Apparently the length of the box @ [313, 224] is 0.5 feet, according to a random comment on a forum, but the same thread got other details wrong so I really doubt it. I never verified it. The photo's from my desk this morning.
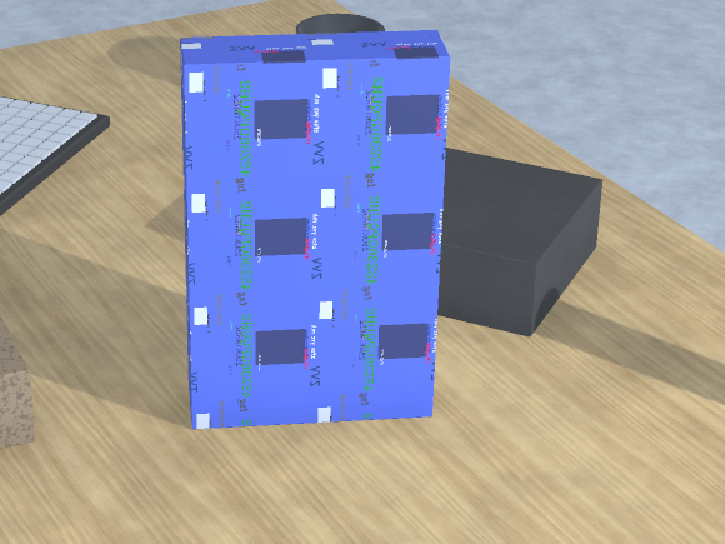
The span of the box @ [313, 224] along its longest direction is 1 foot.
